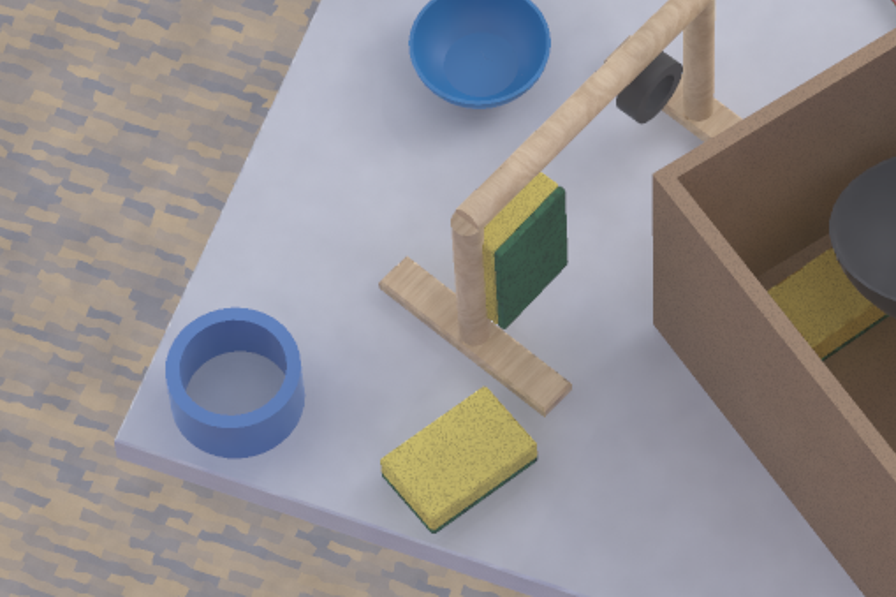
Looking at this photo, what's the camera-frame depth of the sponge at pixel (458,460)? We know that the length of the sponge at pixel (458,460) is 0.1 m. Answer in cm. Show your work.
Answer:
Real size: about 10.0 cm (as stated)
Edges: (403, 499), (515, 419)
Size in the image = sqrt((515 - 403)^2 + (499 - 419)^2) = 138 px
Focal length: about 5280 px
Distance = focal length * real size / size in the image = 5280 * 10.0 / 138 = 382.6 cm
